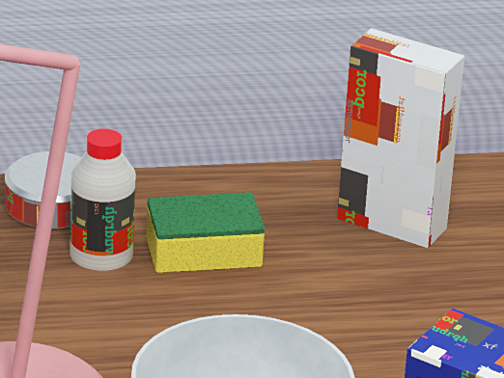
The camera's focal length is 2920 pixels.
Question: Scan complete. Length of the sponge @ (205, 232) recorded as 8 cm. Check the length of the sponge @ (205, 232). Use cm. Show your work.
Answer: Real span = 8.0 cm (given)
There's nothing to calculate: the length is 8.0 cm.
